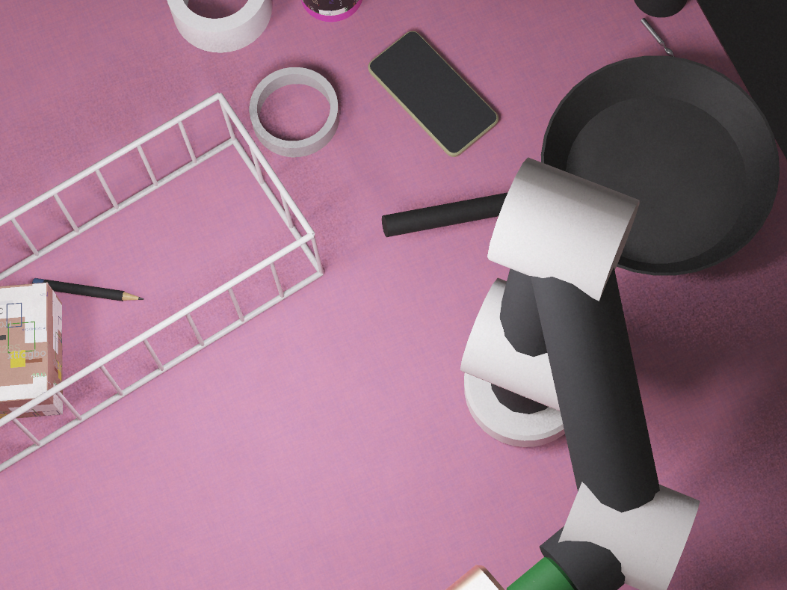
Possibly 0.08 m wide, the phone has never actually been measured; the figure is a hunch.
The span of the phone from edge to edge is 0.07 m.
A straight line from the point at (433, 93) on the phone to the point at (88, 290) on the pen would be 0.41 m long.
